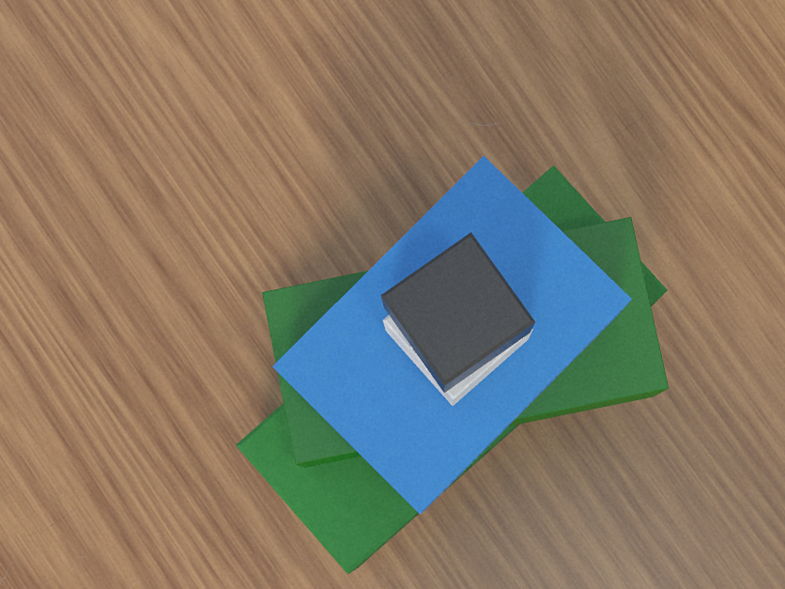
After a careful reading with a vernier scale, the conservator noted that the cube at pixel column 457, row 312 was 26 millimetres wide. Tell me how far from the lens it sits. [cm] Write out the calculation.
Actual size ≈ 2.6 cm (from the question)
Opposite edges: (410, 345), (505, 279)
Size in pixels = √((505 - 410)² + (345 - 279)²) = 116 px
Focal length ≈ 1720 px
Distance from the camera = focal length · actual size / size in pixels = 1720 · 2.6 / 116 = 38.6 cm
